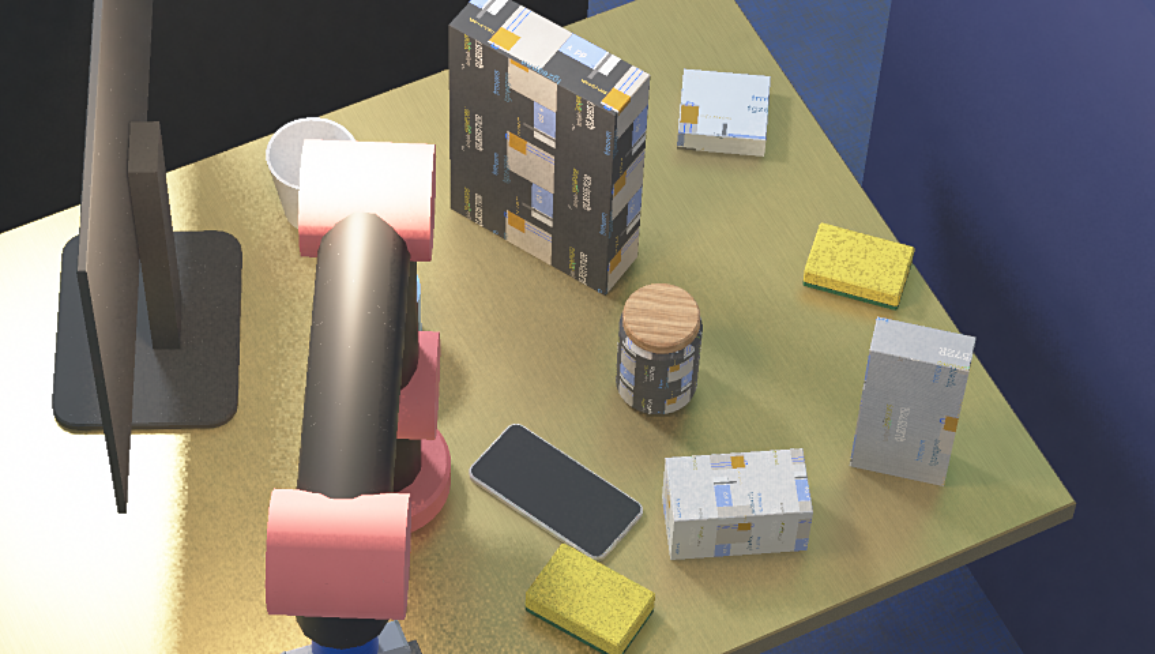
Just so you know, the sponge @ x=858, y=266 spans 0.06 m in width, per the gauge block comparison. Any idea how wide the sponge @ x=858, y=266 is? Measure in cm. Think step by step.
Actual size = 6.0 cm (as stated)
There's nothing to calculate: the width is 6.0 cm.
